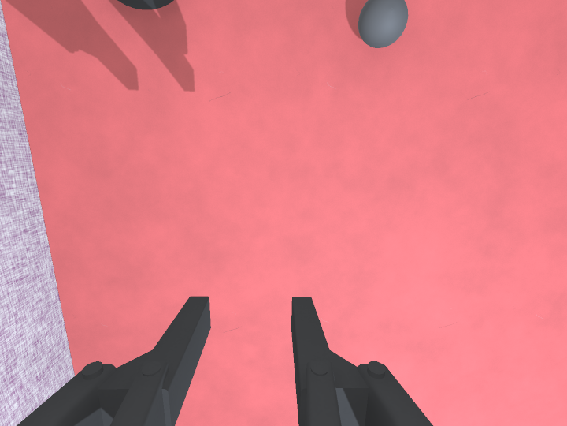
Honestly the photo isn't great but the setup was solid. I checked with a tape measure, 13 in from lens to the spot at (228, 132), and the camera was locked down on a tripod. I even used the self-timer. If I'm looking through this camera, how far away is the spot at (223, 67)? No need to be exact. About 12 in
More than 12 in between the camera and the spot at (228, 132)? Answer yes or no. Yes
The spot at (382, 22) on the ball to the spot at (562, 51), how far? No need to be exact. About 9 in
